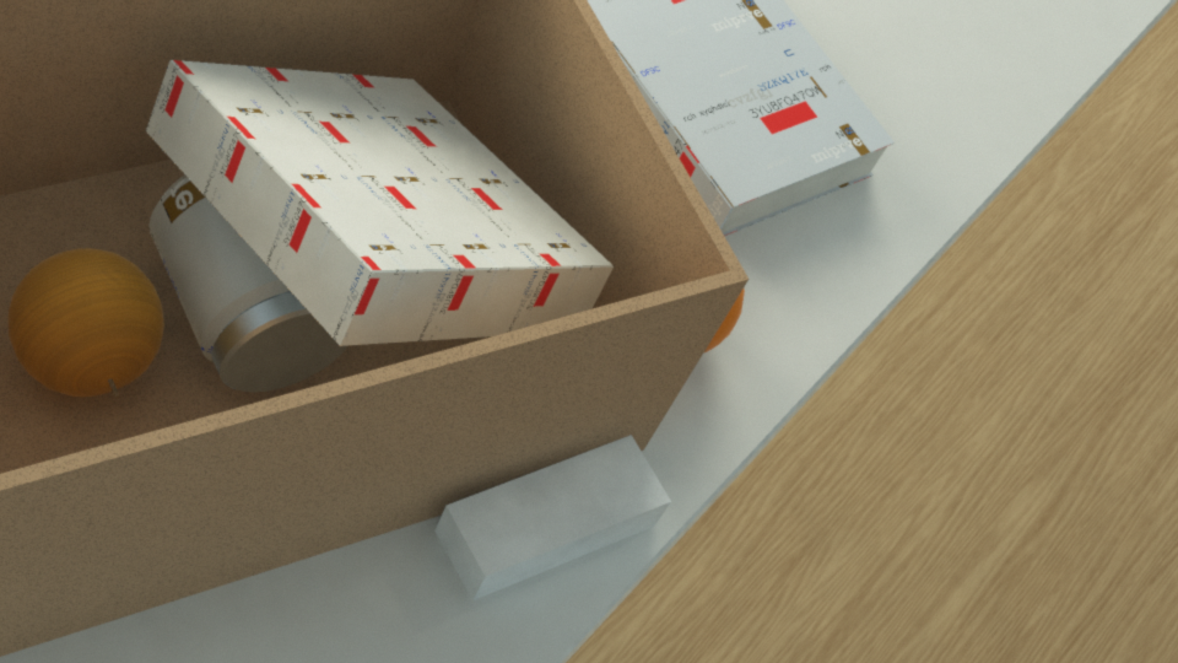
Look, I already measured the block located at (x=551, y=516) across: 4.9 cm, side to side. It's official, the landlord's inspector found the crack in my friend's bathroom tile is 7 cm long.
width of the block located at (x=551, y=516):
4.9 cm
